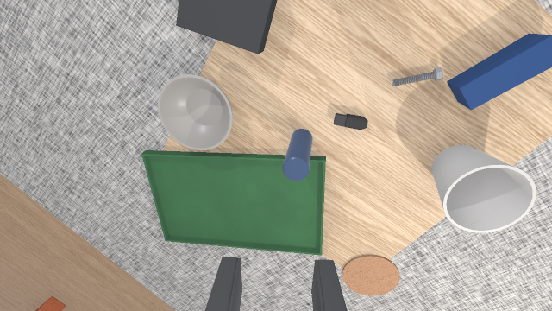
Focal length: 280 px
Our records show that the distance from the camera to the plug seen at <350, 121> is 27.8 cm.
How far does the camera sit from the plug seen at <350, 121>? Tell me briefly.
I'll go with the given 27.8 cm.

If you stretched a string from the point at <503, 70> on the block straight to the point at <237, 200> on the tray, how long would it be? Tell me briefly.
Straight line: 29.6 cm.

